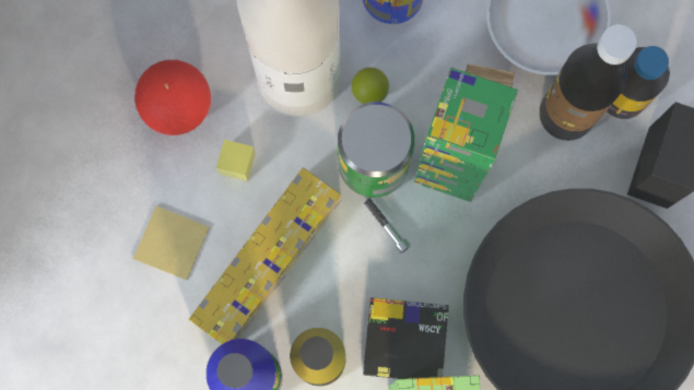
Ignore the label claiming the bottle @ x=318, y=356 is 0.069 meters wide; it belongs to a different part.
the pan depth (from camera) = 1.157 meters
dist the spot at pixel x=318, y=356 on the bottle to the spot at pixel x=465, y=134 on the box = 0.238 meters
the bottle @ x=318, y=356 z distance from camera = 1.022 meters
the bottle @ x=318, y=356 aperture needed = 0.051 meters
